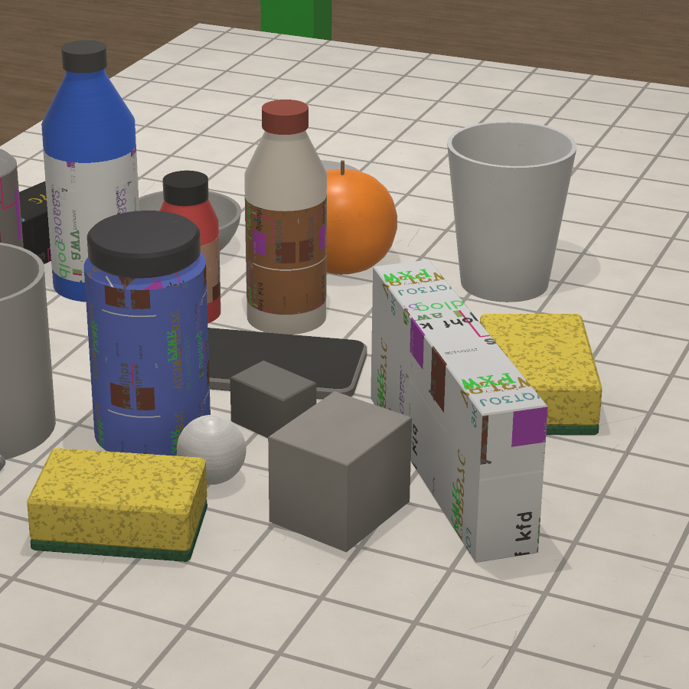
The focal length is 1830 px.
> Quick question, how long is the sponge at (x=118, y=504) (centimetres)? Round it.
About 10 cm
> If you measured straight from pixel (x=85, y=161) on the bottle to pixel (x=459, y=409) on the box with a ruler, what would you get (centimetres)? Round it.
About 37 cm
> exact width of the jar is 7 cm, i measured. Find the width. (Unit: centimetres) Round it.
7 cm
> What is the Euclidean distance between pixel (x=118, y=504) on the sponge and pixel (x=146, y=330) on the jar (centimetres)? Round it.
About 11 cm
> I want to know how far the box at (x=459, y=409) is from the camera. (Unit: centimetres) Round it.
About 99 cm
